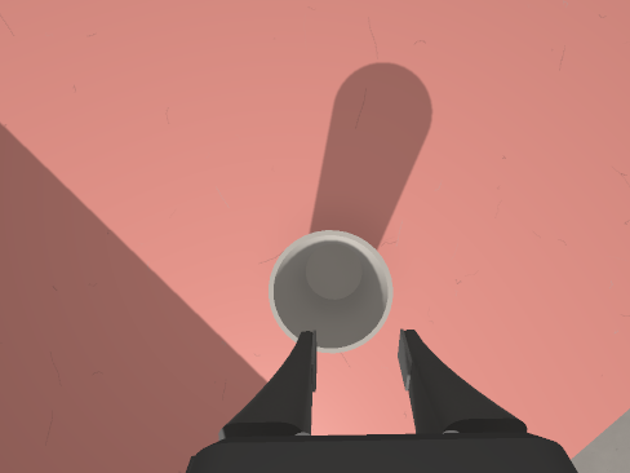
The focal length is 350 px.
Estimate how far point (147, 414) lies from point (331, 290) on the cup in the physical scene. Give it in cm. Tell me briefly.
Close to 19.5 cm.
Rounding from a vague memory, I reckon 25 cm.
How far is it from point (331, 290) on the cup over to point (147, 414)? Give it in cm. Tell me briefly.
About 19.5 cm.
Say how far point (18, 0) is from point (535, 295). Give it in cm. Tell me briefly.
Straight line: 48 cm.
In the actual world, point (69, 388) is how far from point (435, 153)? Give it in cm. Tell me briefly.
It's about 37.1 cm.
